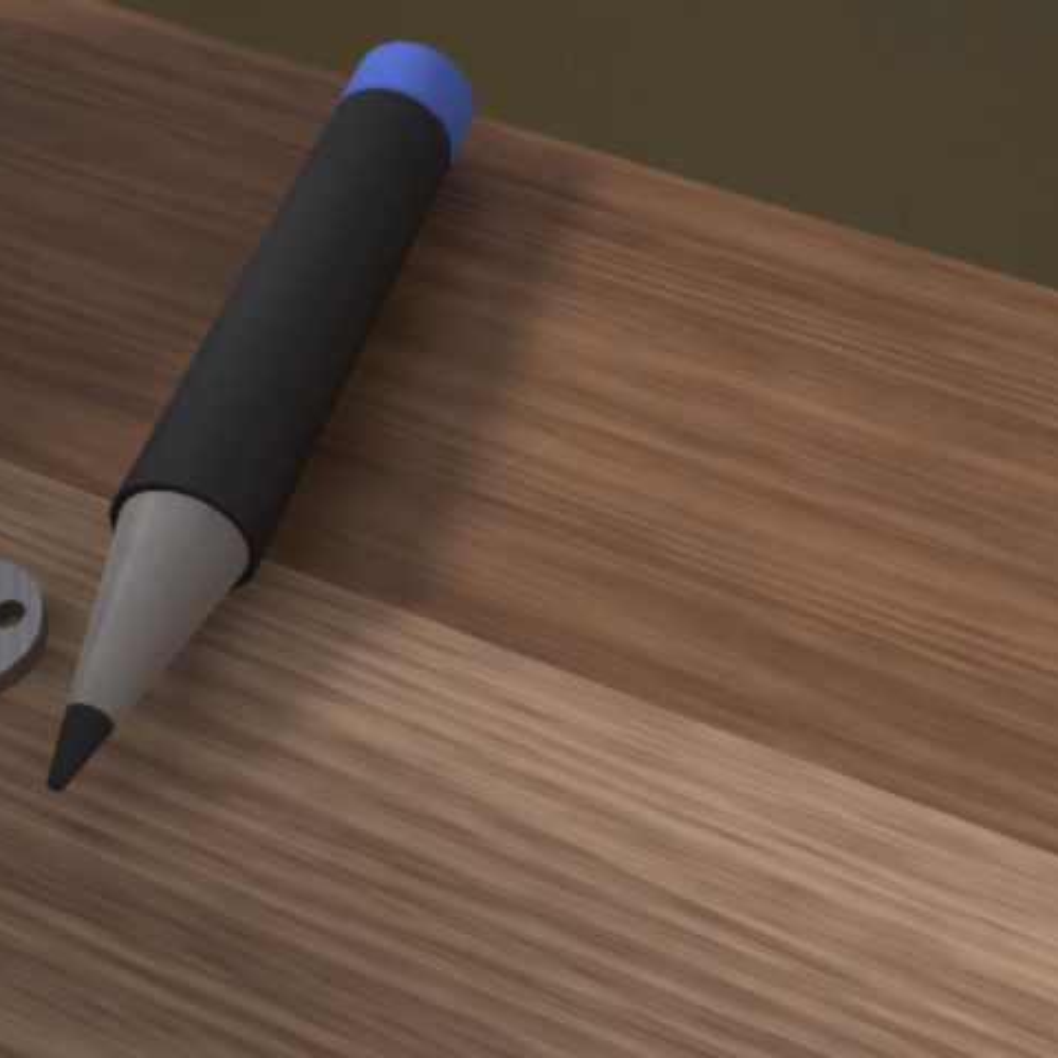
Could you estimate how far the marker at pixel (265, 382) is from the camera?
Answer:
0.213 m.
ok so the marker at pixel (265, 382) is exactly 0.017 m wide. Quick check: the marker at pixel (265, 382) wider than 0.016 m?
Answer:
Yes.
